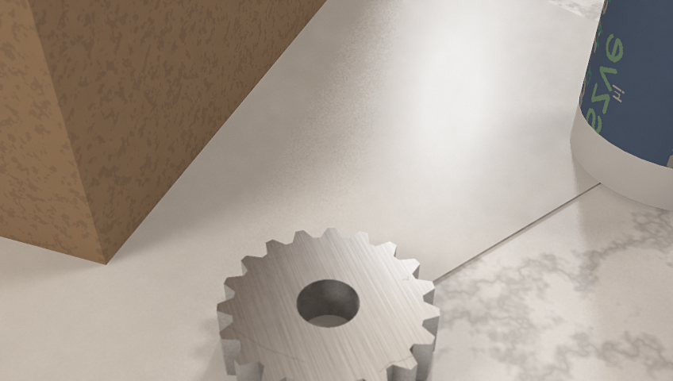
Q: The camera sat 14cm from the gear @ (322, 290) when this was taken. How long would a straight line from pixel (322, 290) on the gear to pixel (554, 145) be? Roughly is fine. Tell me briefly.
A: 9cm
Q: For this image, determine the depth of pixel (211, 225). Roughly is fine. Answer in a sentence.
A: That's 17cm.
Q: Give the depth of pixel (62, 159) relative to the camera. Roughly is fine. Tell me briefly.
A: Depth: 14cm.
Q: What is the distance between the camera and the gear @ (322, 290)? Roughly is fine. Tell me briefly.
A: 14cm, as you mentioned.
